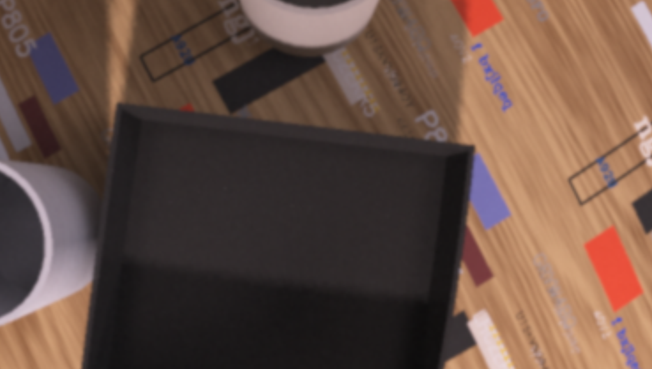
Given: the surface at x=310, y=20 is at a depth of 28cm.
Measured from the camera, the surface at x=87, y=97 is 35cm away.
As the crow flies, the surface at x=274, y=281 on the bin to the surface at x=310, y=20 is 13.1cm.
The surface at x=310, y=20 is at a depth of 28cm.
